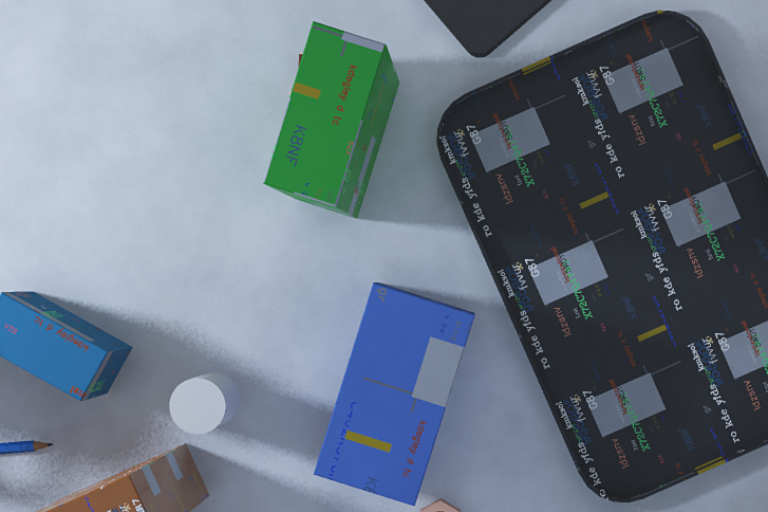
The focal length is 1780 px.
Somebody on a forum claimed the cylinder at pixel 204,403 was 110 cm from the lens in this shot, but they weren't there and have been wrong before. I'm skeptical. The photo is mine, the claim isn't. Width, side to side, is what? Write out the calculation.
Depth: about 106.0 cm
Opposite edges: (192, 378), (216, 427)
Span in the image = sqrt((216 - 192)^2 + (427 - 378)^2) = 55 px
Physical span = depth * span in the image / focal length = 106.0 * 55 / 1780 = 3.3 cm
